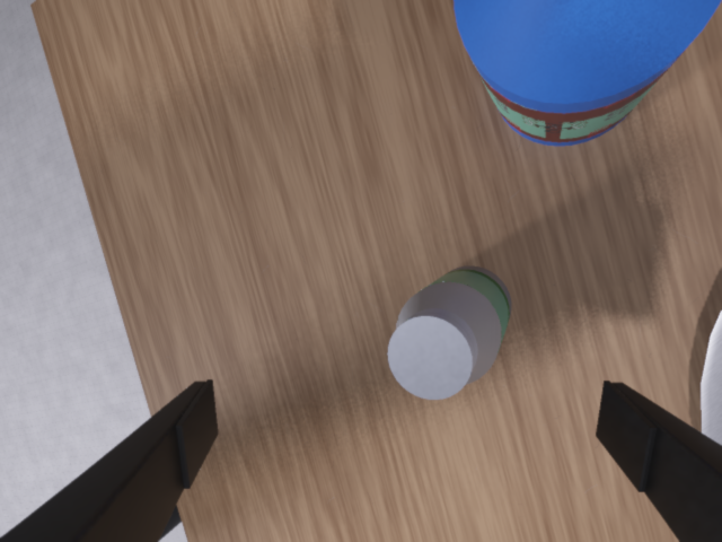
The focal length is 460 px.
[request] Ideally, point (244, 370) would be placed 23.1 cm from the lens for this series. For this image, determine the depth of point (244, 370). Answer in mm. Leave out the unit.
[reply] 309
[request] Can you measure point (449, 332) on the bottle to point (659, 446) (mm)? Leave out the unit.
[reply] 67
